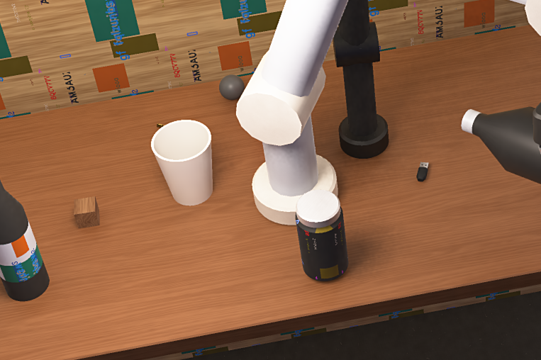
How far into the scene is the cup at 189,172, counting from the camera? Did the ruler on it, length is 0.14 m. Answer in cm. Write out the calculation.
True size = 14.0 cm (from the question)
Edges: (180, 120), (183, 204)
Size in the image = √((183 - 180)² + (204 - 120)²) = 84 px
Focal length ≈ 1240 px
Distance from the camera = focal length × true size / size in the image = 1240 × 14.0 / 84 = 206.7 cm
